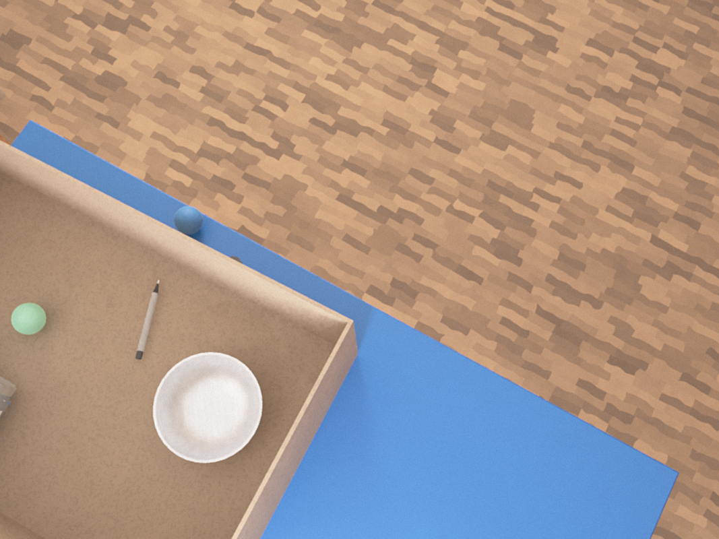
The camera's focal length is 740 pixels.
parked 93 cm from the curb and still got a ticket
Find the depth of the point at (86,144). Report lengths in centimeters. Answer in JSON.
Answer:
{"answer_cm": 205}
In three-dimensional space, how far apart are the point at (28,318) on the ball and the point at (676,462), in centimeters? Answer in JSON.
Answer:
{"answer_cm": 151}
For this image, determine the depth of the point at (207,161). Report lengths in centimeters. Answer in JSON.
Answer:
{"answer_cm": 203}
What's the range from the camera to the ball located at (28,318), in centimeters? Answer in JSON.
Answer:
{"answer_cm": 100}
